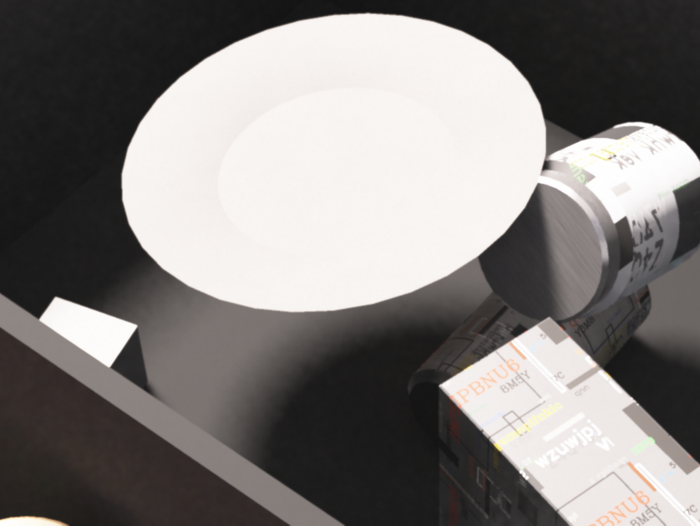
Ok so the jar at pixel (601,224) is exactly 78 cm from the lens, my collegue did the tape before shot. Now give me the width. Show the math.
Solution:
Depth = 78.0 cm, as given
Opposite edges: (553, 154), (635, 291)
Apparent size = √((635 − 553)² + (291 − 154)²) = 160 px
Focal length ≈ 1920 px
Real size = depth × apparent size ÷ focal length = 78.0 × 160 ÷ 1920 = 6.5 cm
